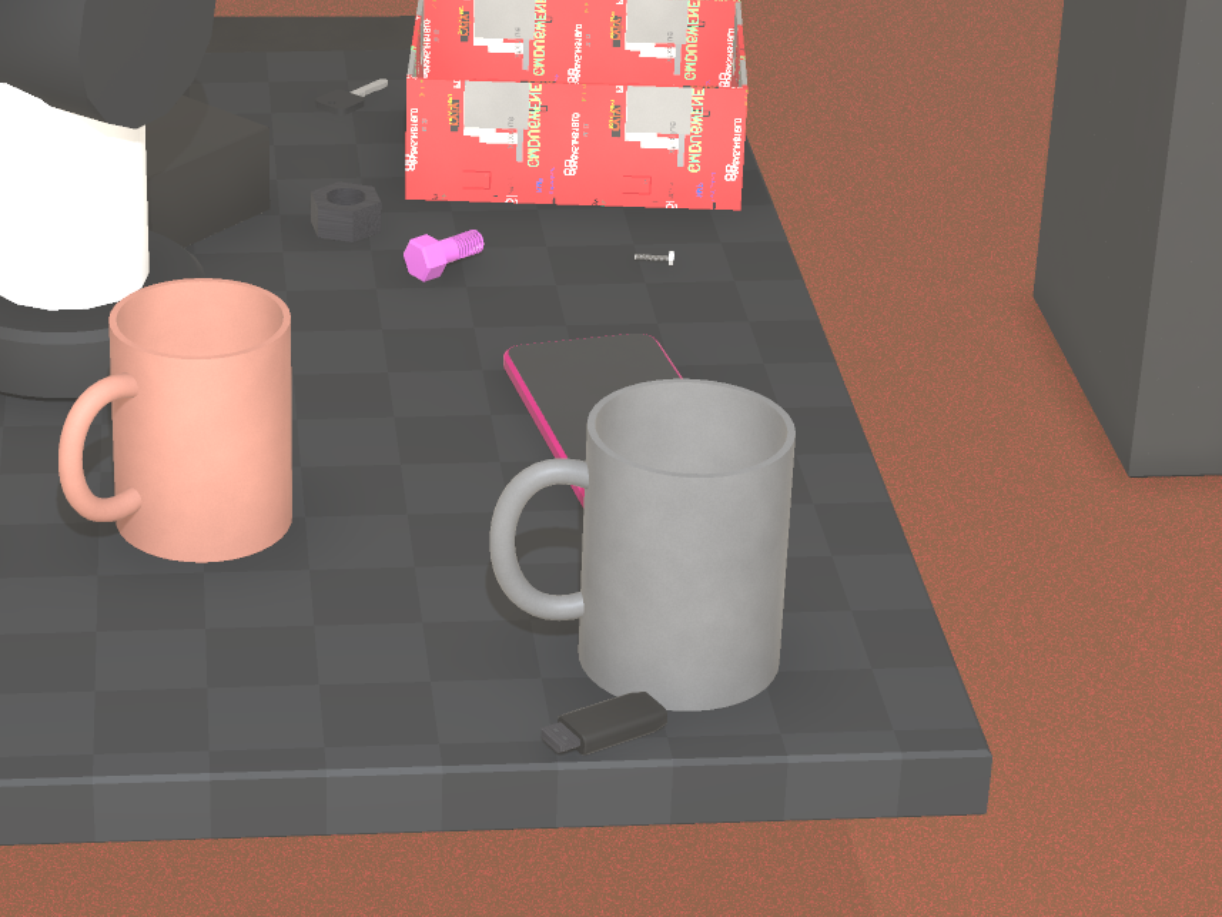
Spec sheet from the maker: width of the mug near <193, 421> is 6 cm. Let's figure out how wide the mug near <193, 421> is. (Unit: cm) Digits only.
6
